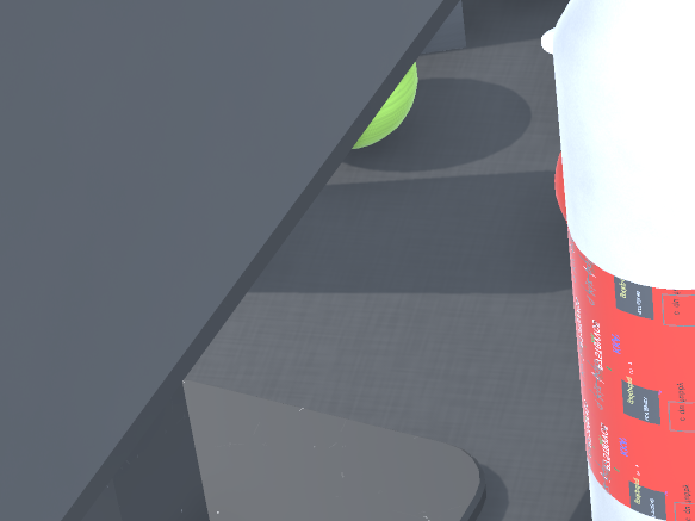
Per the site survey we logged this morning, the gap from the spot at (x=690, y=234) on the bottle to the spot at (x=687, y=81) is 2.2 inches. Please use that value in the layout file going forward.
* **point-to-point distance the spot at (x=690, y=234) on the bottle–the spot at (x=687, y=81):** 2.2 inches.
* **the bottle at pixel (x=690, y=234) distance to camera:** 36.6 inches.
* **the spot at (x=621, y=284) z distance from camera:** 37.5 inches.
